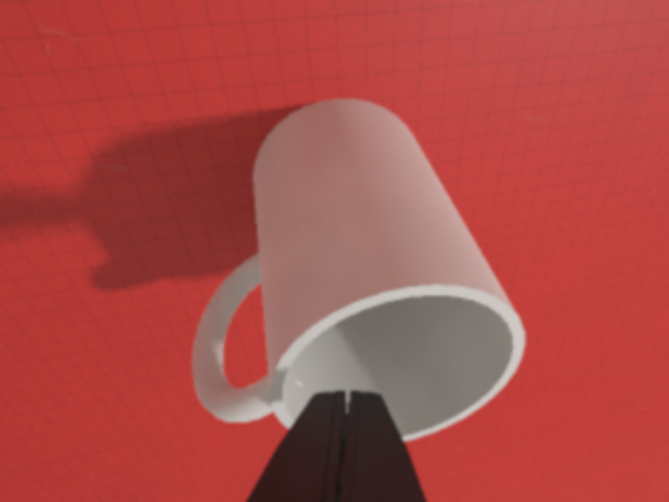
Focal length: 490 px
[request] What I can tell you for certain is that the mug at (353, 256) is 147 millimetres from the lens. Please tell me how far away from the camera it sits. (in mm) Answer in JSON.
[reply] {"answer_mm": 147}
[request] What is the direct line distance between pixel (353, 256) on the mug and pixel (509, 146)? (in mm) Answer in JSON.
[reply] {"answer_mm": 153}
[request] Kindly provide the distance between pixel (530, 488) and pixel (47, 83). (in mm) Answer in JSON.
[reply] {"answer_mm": 641}
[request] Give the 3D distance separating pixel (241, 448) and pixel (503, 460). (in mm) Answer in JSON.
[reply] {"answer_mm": 295}
